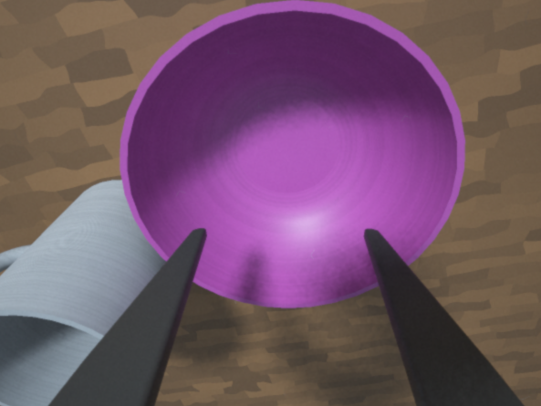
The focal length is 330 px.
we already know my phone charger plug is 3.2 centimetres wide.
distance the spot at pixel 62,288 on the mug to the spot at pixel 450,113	16.6 centimetres.
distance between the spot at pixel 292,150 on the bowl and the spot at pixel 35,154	15.3 centimetres.
